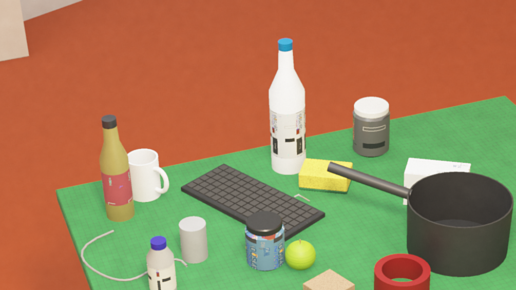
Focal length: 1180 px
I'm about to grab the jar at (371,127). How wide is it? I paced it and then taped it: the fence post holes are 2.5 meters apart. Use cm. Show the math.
Distance from the camera: about 258.9 cm
Opposite edges: (352, 127), (389, 127)
Apparent size = 389 - 352 = 37 px
Real size = distance from the camera * apparent size / focal length = 258.9 * 37 / 1180 = 8.1 cm
